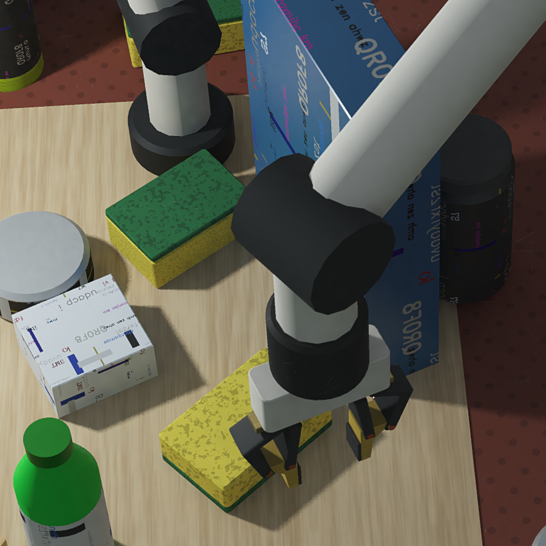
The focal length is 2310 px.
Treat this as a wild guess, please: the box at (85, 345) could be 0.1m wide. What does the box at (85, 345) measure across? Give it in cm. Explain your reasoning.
Distance from the camera ~ 163.7 cm
Edge pixels: (31, 368), (139, 321)
Size in the image = sqrt((139 - 31)**2 + (368 - 321)**2) = 118 px
True size = distance from the camera * size in the image / focal length = 163.7 * 118 / 2310 = 8.4 cm
